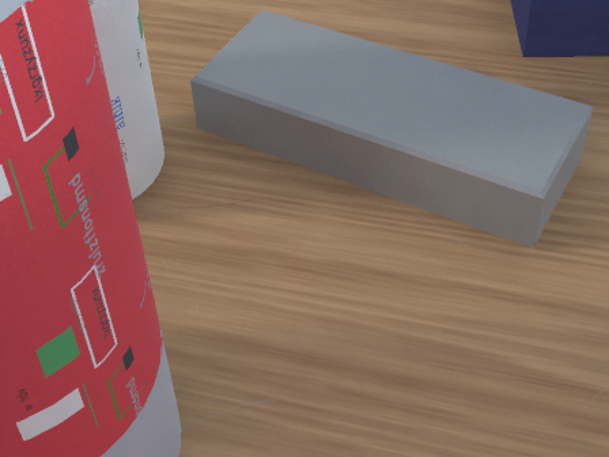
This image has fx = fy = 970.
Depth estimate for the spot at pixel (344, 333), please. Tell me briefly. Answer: 11.3 in, roughly.
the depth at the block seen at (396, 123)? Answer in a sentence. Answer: It's 12.4 in away.
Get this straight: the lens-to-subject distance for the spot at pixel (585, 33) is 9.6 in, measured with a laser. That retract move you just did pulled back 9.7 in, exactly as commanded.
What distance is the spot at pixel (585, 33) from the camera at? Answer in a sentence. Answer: The camera is 9.6 in from the spot at pixel (585, 33).
